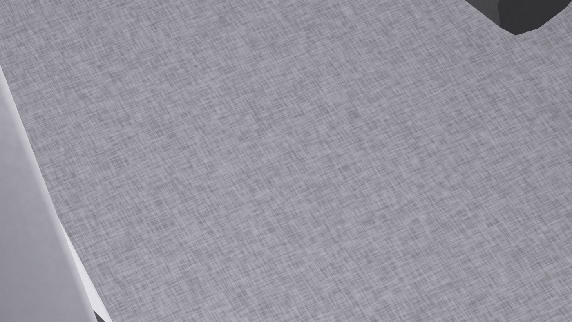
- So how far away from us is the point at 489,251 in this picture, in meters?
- 2.36 m
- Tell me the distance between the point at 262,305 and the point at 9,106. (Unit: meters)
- 1.321 m
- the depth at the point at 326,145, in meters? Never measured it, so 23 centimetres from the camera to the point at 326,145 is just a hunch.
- 2.471 m
